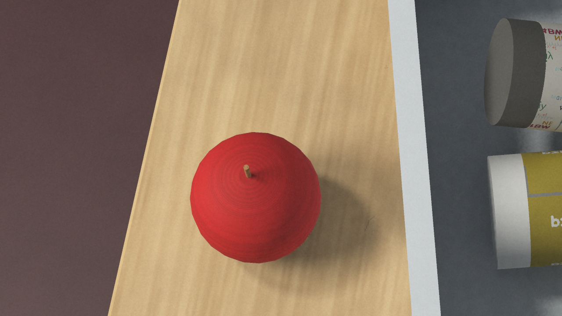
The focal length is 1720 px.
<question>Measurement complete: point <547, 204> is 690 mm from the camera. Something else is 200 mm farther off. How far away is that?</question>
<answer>890 mm.</answer>
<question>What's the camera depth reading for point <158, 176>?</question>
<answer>Roughly 765 mm.</answer>
